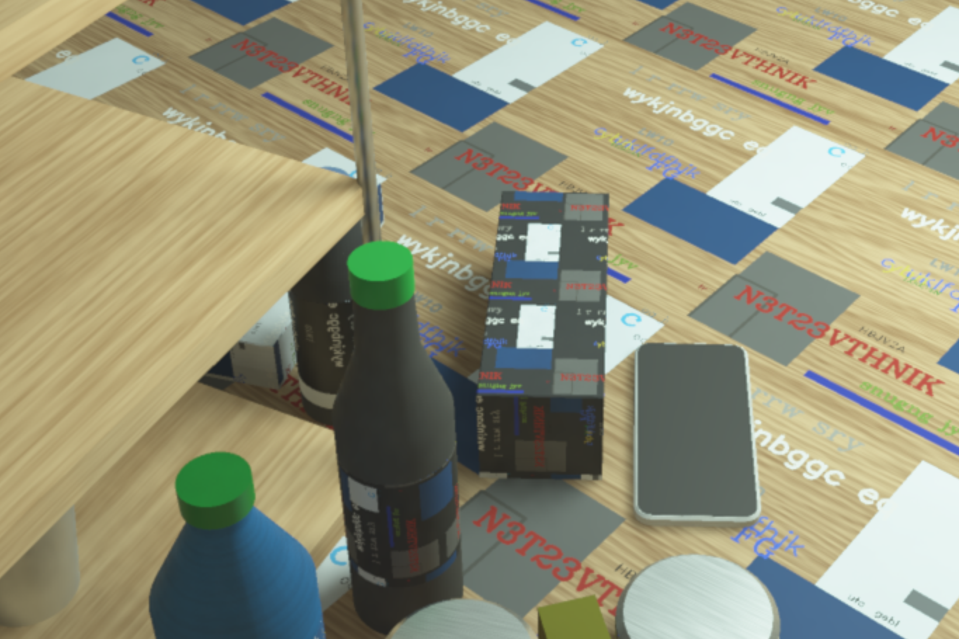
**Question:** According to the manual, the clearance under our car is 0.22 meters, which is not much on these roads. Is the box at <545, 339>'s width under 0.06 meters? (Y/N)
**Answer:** N.

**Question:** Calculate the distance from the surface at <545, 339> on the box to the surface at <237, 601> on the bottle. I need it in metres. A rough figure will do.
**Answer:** 0.32 meters.

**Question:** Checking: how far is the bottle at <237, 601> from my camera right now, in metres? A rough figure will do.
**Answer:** 0.62 meters.

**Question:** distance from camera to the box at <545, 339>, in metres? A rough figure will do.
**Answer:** 0.91 meters.

